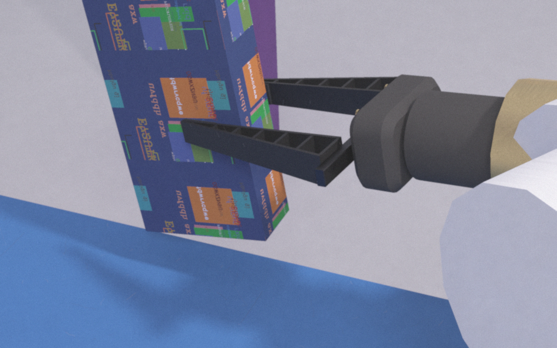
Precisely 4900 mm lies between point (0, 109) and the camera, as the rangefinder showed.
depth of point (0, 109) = 4900 mm
